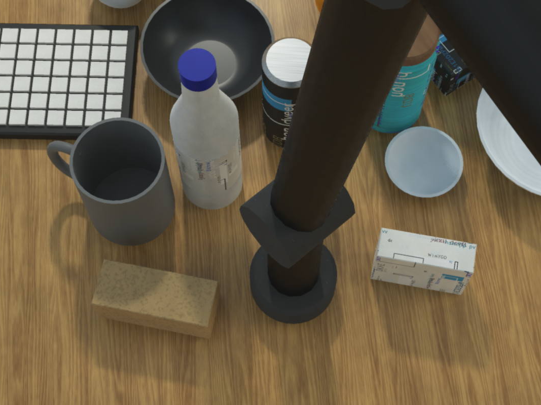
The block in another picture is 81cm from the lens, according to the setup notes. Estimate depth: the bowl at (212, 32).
107.8cm
